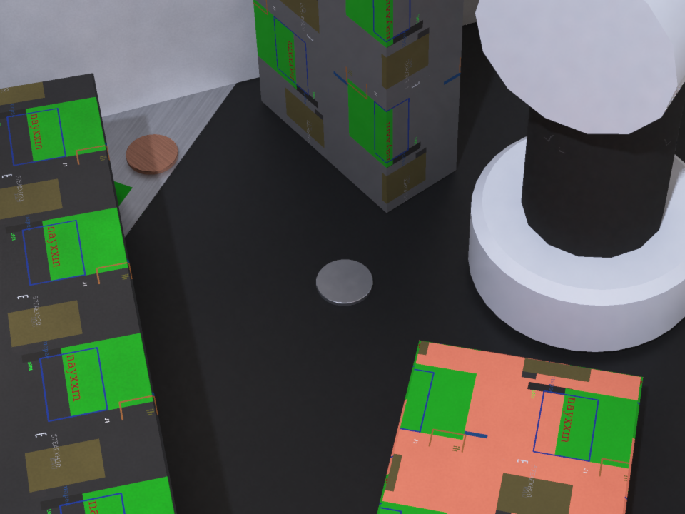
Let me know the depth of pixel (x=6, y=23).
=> 641 mm.
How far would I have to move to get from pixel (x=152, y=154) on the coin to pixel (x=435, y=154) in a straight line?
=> 117 mm.
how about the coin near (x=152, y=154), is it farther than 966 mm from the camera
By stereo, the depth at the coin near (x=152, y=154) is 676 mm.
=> No.
